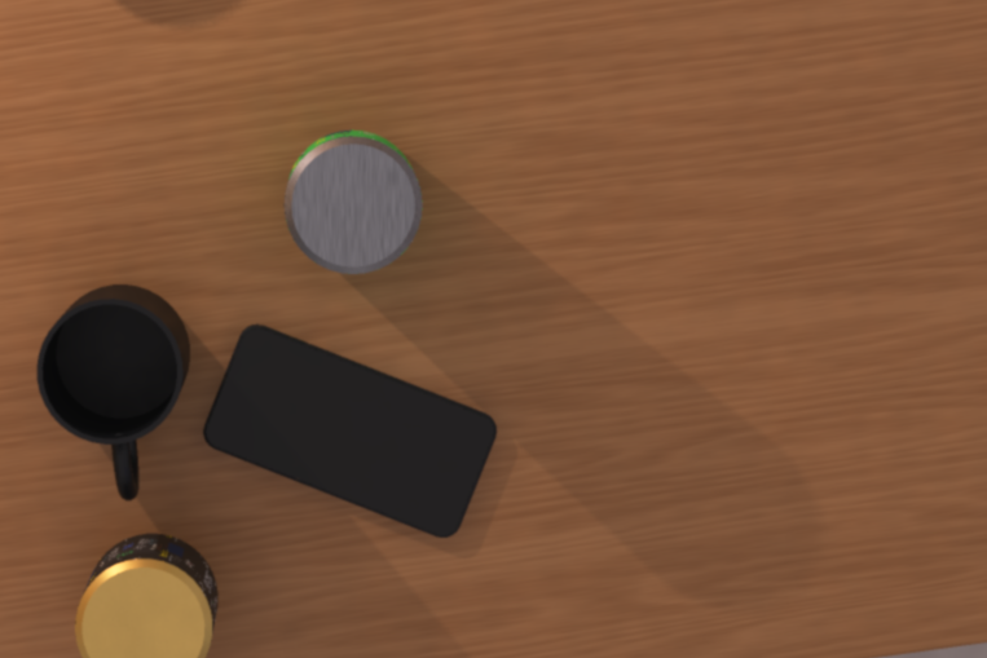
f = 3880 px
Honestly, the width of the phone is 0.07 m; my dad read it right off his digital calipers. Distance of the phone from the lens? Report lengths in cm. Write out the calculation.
Real size = 7.0 cm, as given
Endpoints: (326, 491), (374, 369)
Apparent size = sqrt((374 - 326)^2 + (491 - 369)^2) = 131 px
Distance = focal length * real size / apparent size = 3880 * 7.0 / 131 = 207.3 cm
